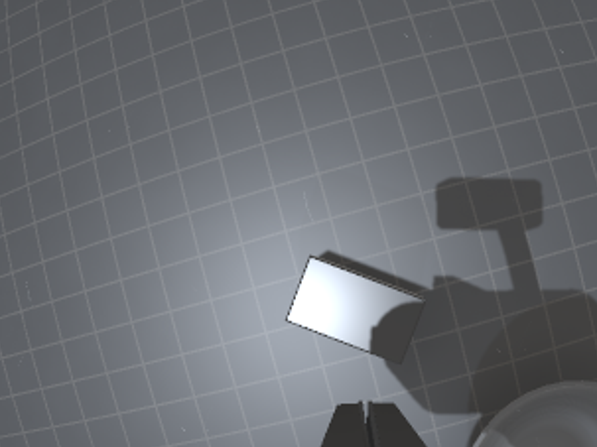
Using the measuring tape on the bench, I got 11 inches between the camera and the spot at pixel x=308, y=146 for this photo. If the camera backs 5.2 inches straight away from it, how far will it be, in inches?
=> 16.2 inches.
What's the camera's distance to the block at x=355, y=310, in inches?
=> ~9.2 inches.
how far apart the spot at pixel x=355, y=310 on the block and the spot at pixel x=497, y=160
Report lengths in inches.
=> ~4.2 inches.
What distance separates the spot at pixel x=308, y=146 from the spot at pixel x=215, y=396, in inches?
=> ~5.3 inches.
